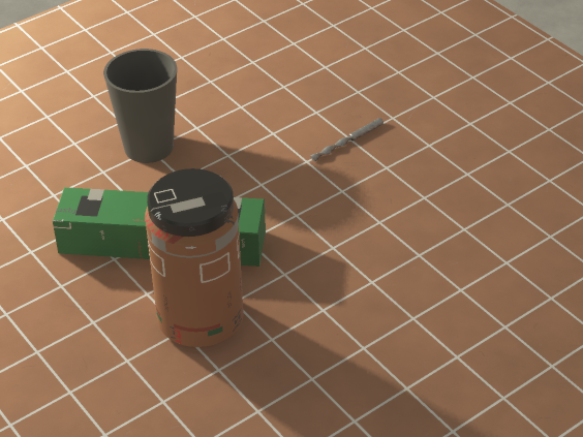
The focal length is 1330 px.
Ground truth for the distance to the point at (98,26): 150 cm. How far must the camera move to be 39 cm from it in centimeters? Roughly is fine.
111 cm
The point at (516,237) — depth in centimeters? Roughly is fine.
~124 cm
